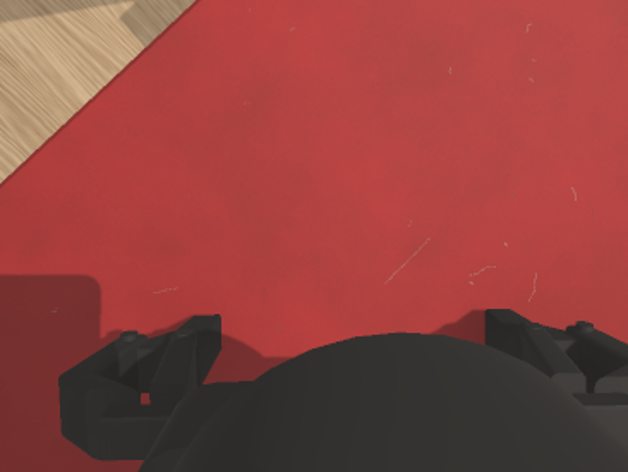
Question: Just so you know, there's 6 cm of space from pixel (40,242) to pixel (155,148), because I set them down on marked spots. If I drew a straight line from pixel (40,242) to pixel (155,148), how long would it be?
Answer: 6 cm.

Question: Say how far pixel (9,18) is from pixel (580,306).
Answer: 118 cm.

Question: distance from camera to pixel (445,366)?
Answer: 6 cm.

